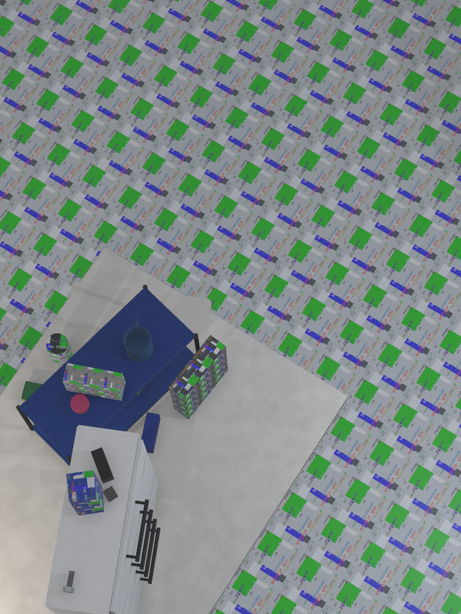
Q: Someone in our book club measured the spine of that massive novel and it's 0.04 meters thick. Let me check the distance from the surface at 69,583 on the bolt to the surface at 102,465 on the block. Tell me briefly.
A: Estimated: 0.31 meters.
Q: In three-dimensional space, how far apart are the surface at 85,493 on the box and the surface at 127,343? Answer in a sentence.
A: They're about 0.77 meters apart.
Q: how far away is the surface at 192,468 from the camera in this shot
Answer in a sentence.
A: That's 4.78 meters.
